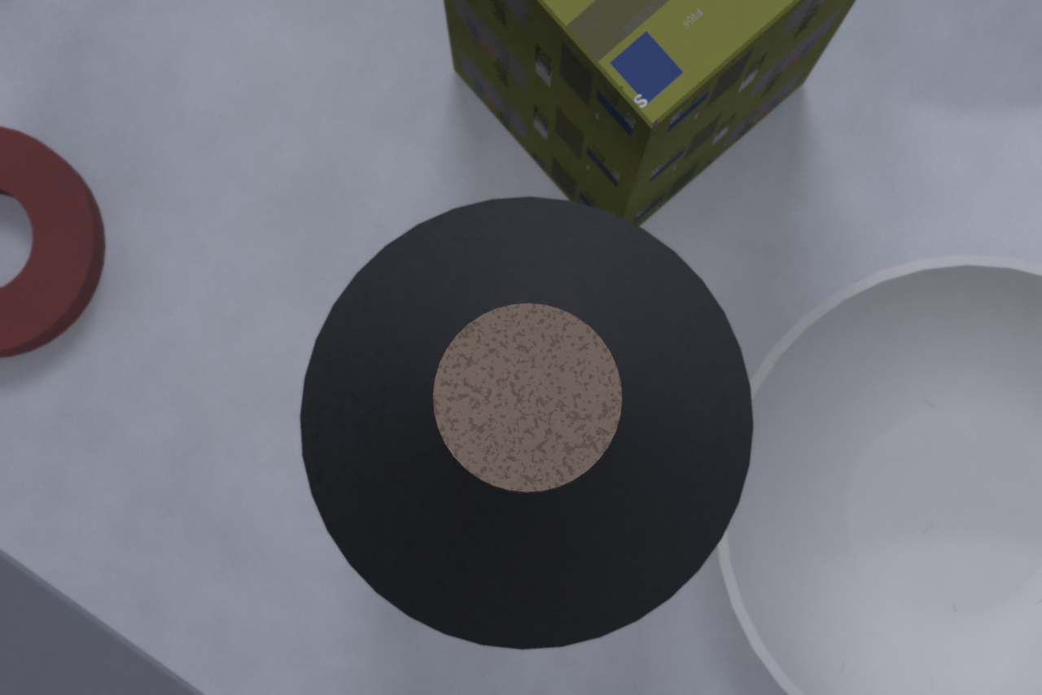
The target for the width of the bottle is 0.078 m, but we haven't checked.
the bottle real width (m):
0.087
